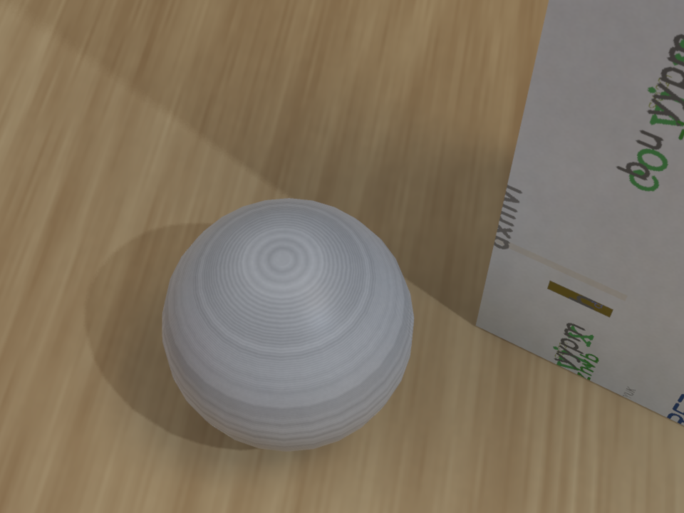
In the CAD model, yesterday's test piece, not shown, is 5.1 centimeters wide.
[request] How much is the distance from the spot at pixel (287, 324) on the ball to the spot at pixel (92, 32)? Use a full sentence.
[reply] Measured in 3D, the distance from the spot at pixel (287, 324) on the ball to the spot at pixel (92, 32) is 15.3 centimeters.
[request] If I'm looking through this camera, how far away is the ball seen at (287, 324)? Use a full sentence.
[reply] The depth of the ball seen at (287, 324) is 22.1 centimeters.
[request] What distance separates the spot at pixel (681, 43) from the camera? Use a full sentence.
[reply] The spot at pixel (681, 43) has a depth from the camera of 17.5 centimeters.
